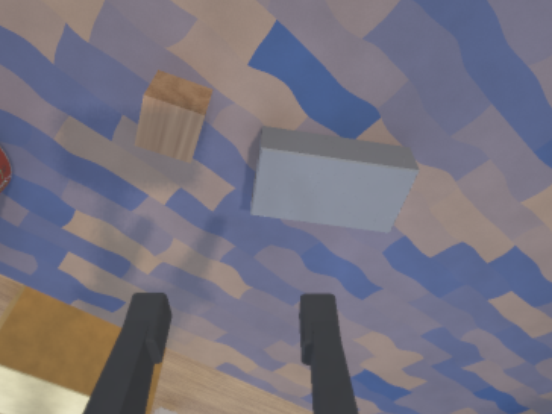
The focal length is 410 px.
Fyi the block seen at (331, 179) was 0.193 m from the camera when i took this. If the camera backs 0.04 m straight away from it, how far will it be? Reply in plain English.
That would be 0.233 m.
